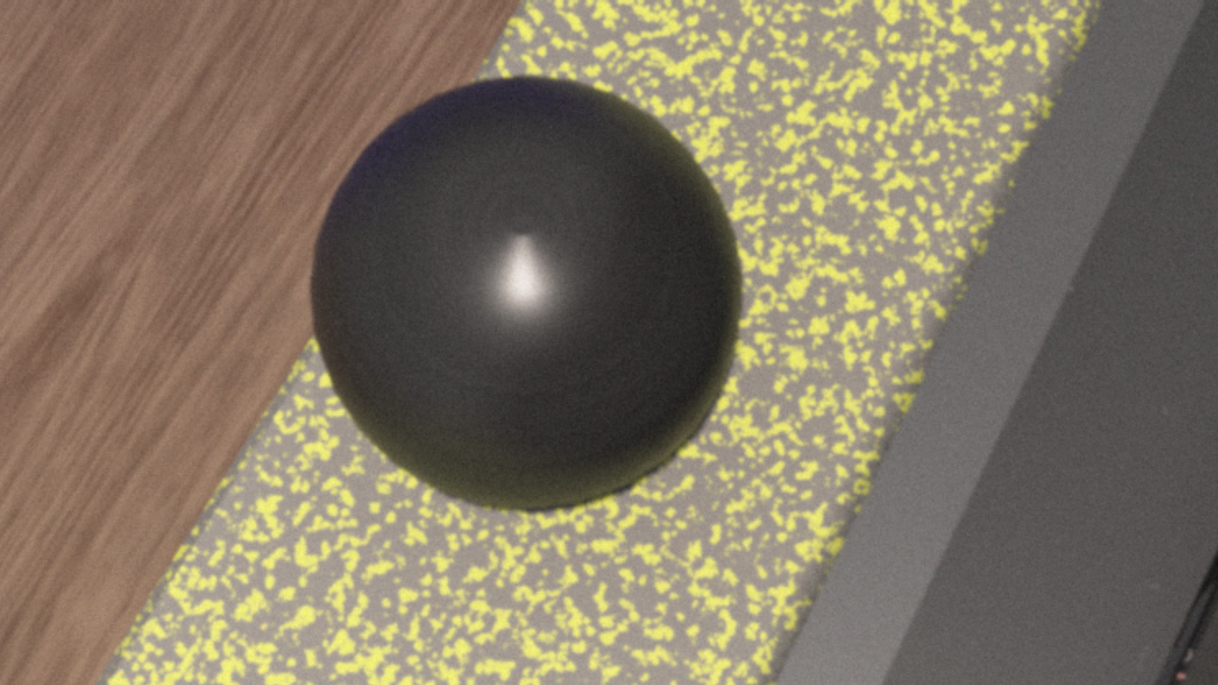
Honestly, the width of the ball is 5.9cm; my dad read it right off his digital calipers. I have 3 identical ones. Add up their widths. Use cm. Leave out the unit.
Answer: 17.7
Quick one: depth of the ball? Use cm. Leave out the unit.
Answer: 40.5
